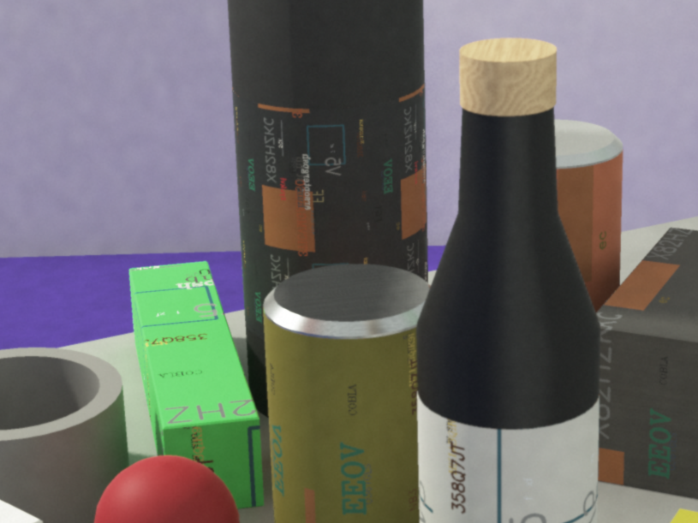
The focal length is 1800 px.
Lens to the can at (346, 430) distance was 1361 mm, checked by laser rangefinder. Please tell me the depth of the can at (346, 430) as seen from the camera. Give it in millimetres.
1361mm
